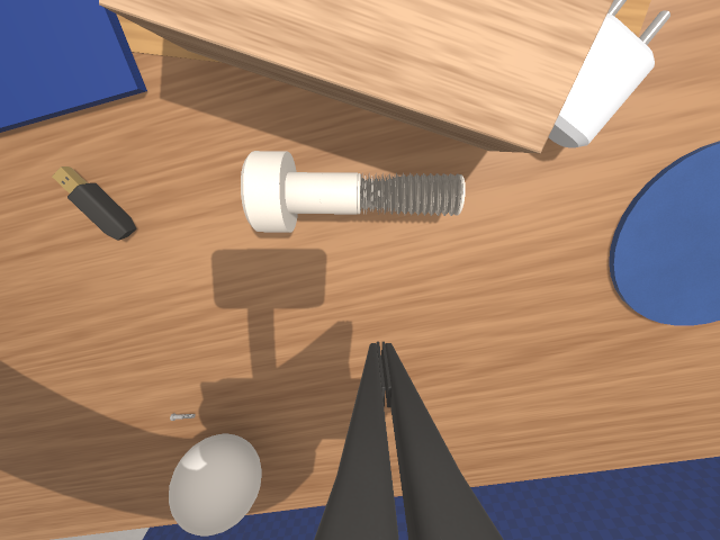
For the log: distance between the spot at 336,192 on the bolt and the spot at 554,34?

0.093 metres.

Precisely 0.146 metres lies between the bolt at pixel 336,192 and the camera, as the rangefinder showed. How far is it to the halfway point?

0.073 metres.

